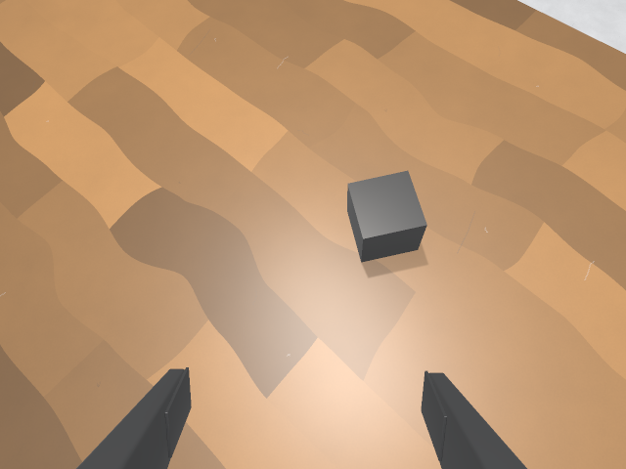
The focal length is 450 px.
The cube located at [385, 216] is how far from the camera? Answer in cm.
Around 22.3 centimeters.
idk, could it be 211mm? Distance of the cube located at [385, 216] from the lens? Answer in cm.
Around 22.3 centimeters.
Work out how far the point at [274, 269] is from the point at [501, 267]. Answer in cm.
Around 12.2 centimeters.
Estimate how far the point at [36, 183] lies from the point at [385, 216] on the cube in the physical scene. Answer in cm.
Around 21.9 centimeters.
